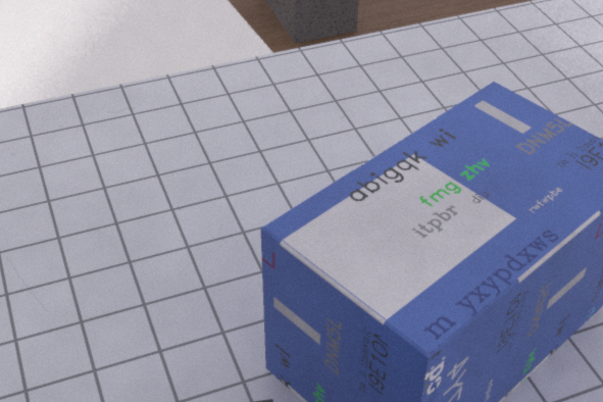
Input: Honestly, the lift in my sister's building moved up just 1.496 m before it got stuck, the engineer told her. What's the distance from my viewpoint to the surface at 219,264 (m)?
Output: 0.373
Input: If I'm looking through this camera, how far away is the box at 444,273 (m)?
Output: 0.266
